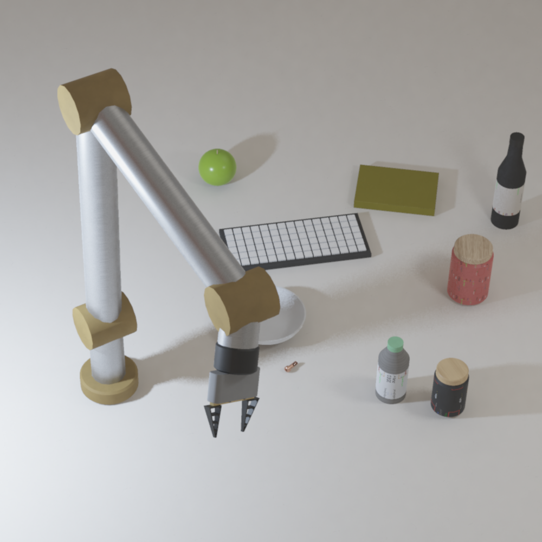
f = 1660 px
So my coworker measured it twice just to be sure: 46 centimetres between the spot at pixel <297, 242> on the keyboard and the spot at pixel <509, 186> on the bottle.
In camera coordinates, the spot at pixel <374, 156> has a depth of 373 centimetres.
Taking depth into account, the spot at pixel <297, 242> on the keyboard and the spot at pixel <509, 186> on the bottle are 46 centimetres apart.
